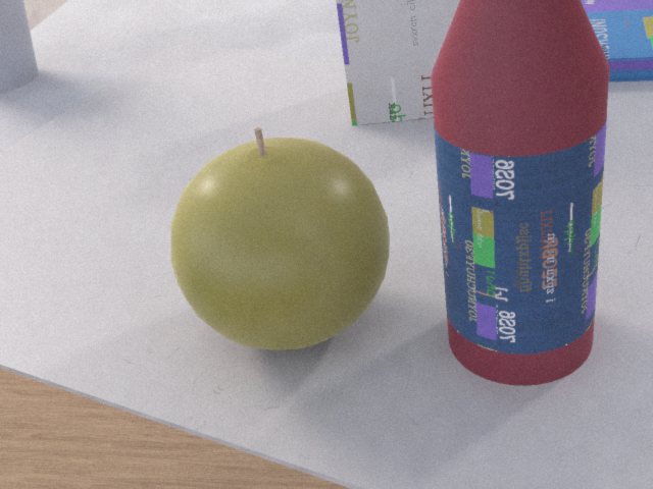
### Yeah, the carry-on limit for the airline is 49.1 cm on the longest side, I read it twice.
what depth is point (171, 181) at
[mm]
452

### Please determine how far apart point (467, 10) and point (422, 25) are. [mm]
212

